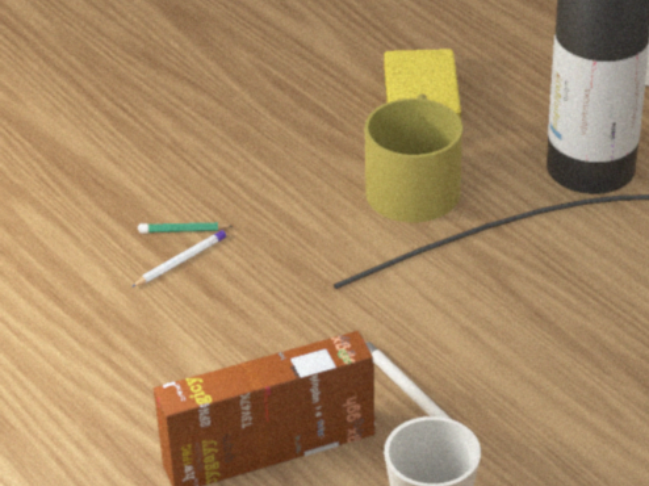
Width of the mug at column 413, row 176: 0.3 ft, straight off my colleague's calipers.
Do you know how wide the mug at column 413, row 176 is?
0.3 ft

